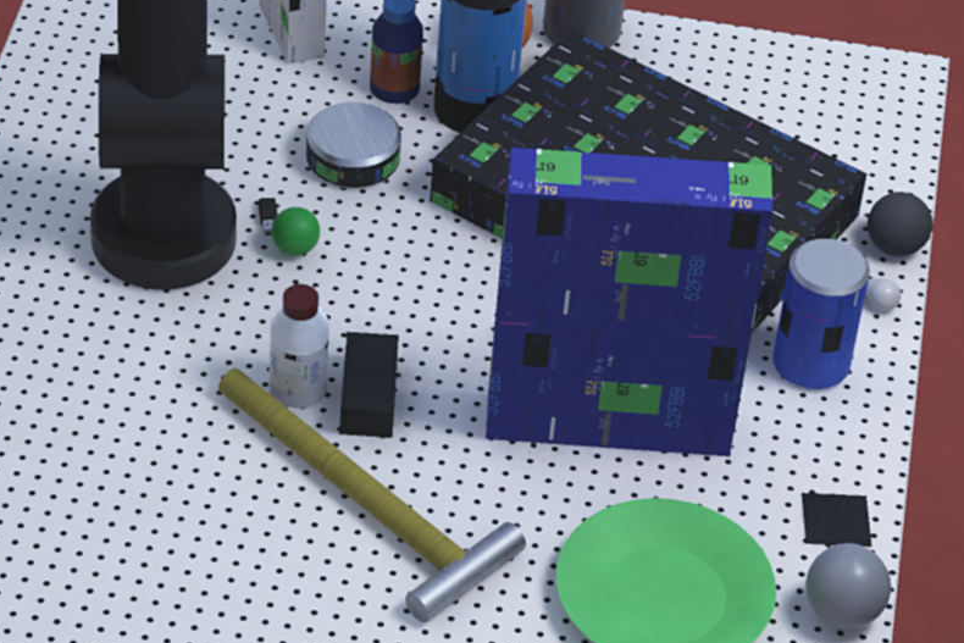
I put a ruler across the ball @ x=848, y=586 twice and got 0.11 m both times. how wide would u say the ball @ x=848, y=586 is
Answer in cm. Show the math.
Actual span ≈ 11.0 cm (given)
No estimate is needed, so the answer is 11.0 cm.
